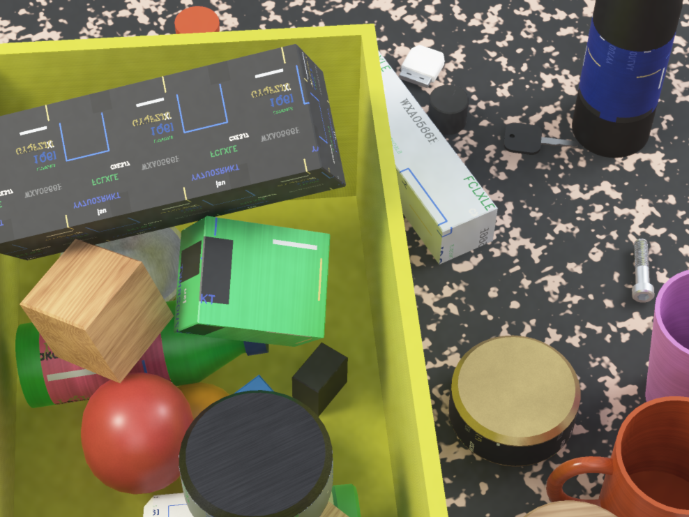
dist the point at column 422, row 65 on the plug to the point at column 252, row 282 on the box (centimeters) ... 35.3
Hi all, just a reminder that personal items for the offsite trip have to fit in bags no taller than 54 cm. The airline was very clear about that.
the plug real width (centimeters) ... 2.9
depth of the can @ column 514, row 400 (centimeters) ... 104.9
